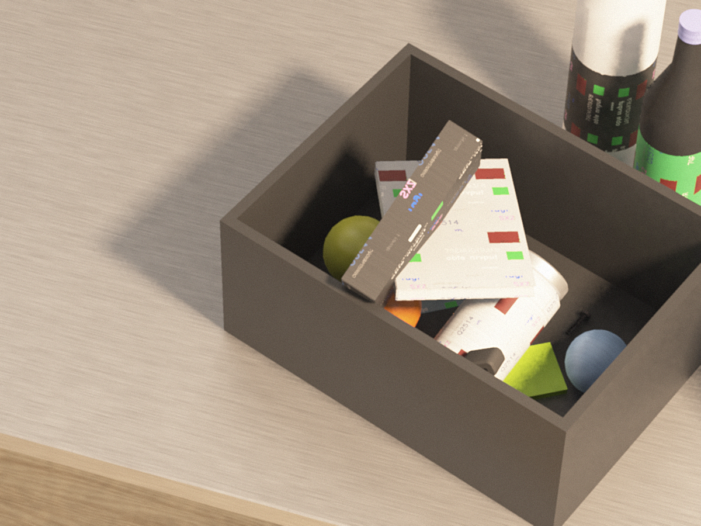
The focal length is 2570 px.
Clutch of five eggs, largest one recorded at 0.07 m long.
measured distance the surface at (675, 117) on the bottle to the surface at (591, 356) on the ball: 0.25 m
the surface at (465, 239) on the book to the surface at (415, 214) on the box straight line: 0.09 m
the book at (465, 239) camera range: 2.46 m
